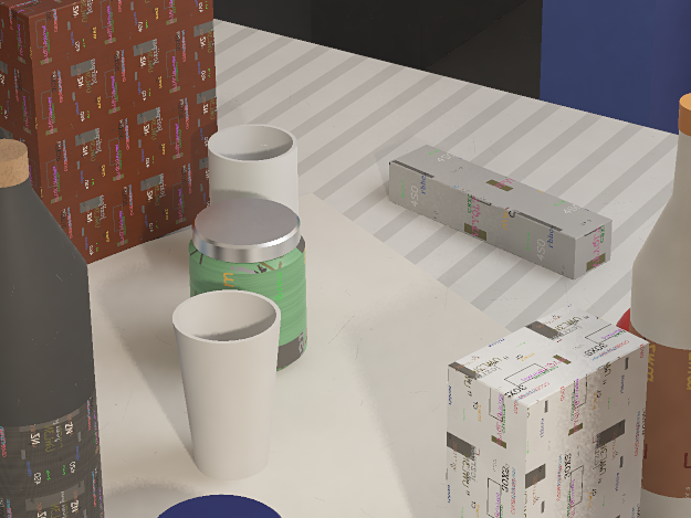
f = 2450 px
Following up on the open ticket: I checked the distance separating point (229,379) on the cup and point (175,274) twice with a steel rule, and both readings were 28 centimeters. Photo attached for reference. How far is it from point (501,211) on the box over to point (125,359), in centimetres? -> 29
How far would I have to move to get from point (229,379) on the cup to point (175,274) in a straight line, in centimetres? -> 28
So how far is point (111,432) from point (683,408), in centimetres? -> 37
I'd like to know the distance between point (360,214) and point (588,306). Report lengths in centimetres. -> 21
